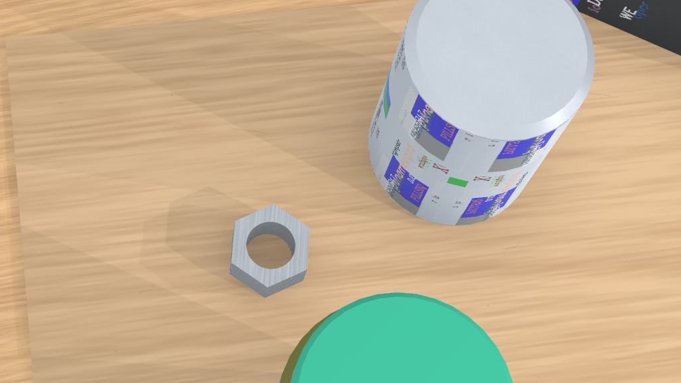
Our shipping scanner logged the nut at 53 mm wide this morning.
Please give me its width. 53 mm
